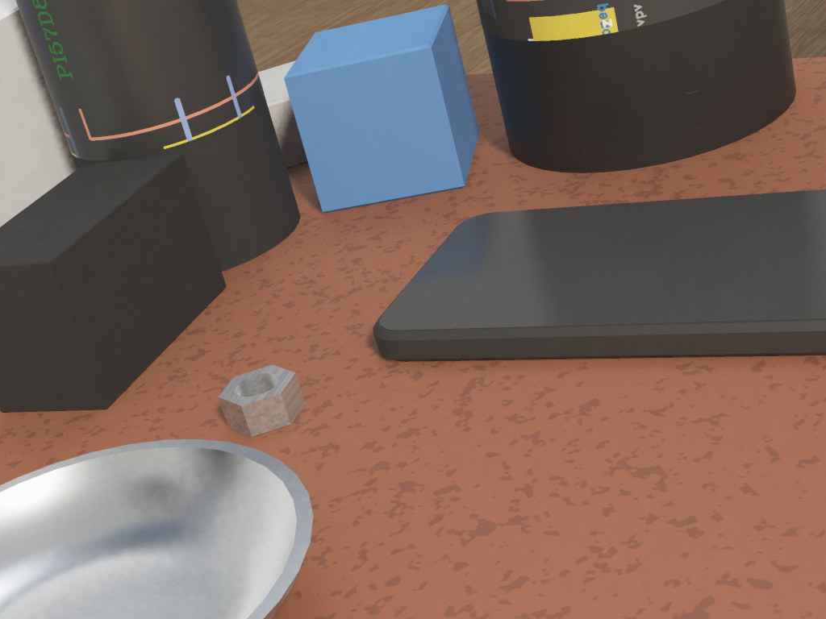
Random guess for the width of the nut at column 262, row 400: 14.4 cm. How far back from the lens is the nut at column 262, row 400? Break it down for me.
True size ≈ 1.8 cm
Endpoints: (223, 413), (300, 388)
Size in the image = sqrt((300 - 223)^2 + (413 - 388)^2) = 81 px
Focal length ≈ 1450 px
Depth = focal length * true size / size in the image = 1450 * 1.8 / 81 = 32.2 cm
